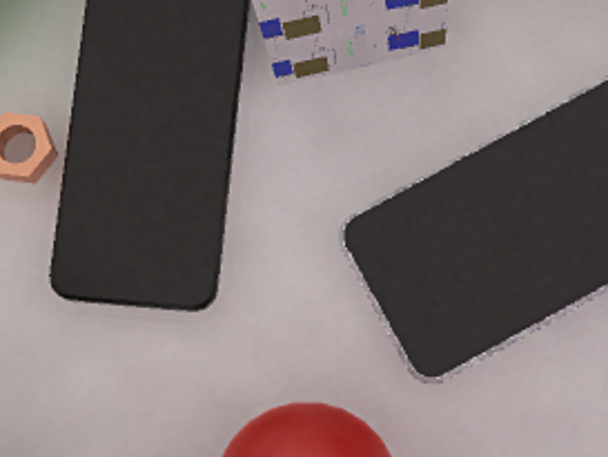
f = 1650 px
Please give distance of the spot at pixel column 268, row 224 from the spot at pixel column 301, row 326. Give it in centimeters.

4.5

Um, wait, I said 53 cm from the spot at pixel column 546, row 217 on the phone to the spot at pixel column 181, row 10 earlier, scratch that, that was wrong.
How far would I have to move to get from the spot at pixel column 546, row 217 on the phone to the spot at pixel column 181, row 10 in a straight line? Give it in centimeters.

17.5

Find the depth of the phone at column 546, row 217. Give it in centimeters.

66.1

